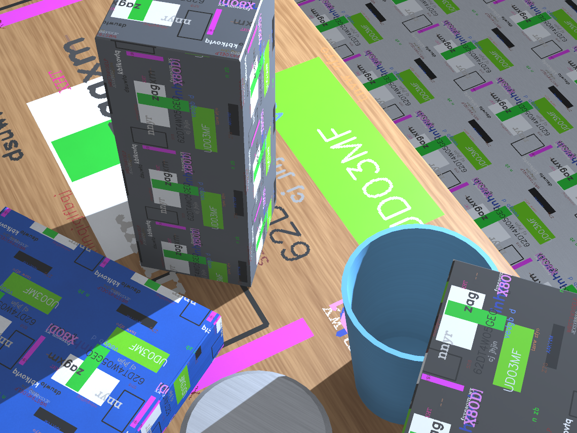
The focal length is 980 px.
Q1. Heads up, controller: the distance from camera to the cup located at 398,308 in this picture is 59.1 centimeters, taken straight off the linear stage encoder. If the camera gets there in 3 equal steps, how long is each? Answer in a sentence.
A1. Going by the figure you gave, it's 19.7 centimeters.

